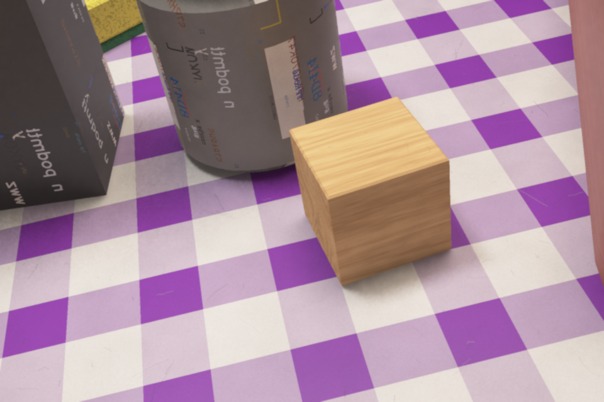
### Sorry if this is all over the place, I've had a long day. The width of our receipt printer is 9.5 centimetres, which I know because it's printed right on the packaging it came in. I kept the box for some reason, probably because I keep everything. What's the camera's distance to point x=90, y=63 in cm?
approx. 34.8 centimetres

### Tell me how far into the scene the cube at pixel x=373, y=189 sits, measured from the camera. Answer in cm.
approx. 25.7 centimetres

